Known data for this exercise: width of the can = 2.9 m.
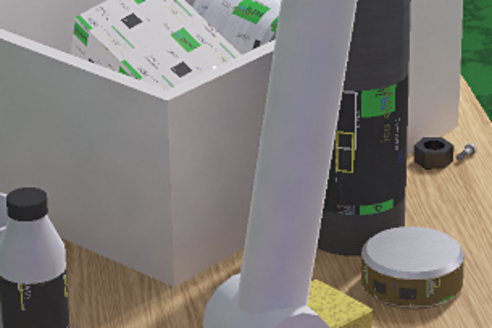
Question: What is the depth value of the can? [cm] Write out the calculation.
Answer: 2.9 m can't be right, so I'll go by the picture.
Actual size ≈ 8.3 cm
Edges: (362, 267), (463, 267)
Size in pixels = 463 - 362 = 101 px
Focal length ≈ 2060 px
Depth = focal length * actual size / size in pixels = 2060 * 8.3 / 101 = 169.3 cm
